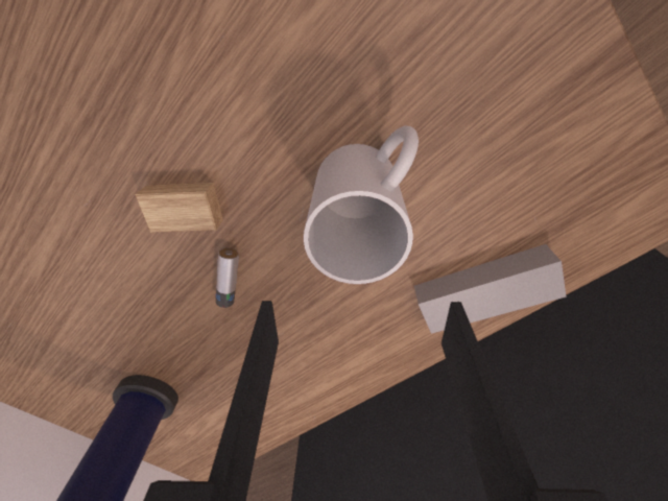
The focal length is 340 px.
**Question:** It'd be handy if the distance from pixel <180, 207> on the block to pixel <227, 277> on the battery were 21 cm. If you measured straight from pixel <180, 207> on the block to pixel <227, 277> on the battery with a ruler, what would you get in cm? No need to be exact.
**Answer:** 9

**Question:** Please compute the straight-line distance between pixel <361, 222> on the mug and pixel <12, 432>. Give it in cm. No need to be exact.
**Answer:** 66

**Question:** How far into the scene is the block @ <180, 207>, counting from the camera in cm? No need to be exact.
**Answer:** 31

